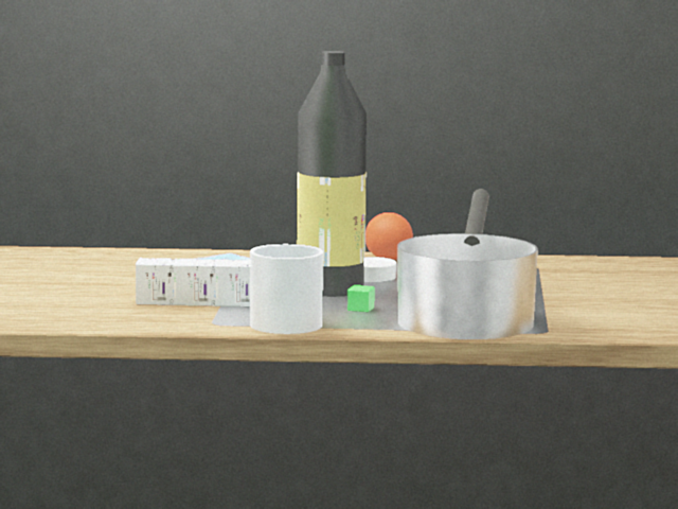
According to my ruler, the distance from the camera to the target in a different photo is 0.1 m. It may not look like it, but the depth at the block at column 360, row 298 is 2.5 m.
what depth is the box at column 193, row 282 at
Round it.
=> 2.5 m.
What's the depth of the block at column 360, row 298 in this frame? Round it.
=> 2.5 m.
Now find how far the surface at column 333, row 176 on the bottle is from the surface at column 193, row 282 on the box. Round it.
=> 0.2 m.
